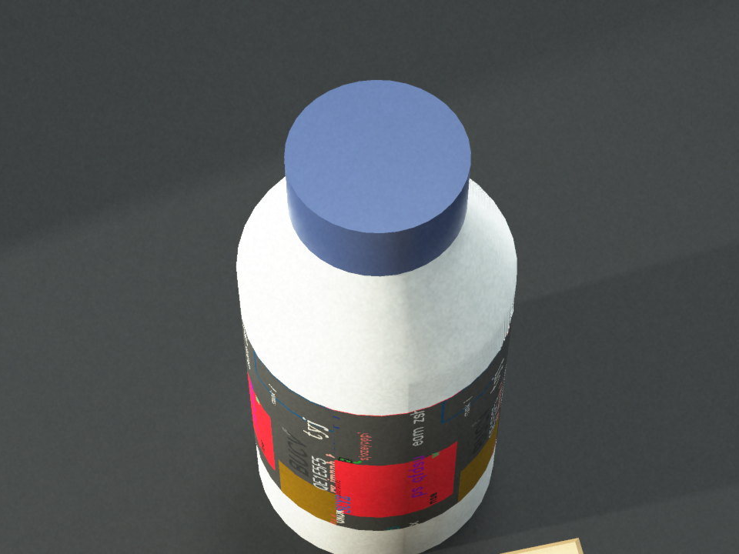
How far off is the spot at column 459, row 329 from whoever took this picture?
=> 12.7 in
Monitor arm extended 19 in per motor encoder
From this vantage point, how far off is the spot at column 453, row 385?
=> 13 in
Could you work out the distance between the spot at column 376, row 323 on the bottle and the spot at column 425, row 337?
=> 0.4 in
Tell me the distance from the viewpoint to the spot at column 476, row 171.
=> 17.2 in
